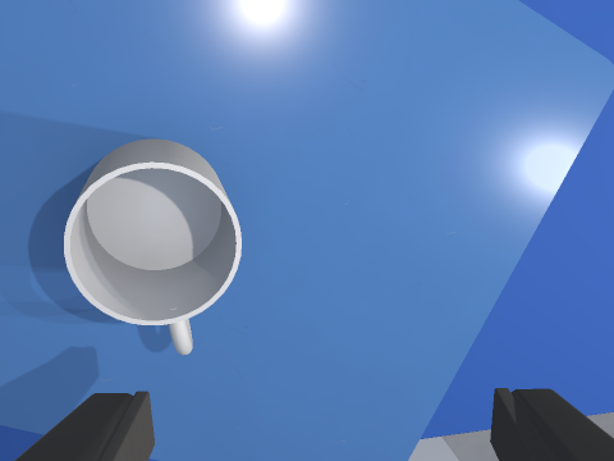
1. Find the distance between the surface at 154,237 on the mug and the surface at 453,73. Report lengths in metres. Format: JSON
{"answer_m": 0.235}
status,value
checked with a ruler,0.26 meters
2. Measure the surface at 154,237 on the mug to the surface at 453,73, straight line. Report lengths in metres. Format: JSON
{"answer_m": 0.26}
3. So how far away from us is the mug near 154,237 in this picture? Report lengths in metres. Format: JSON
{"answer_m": 0.421}
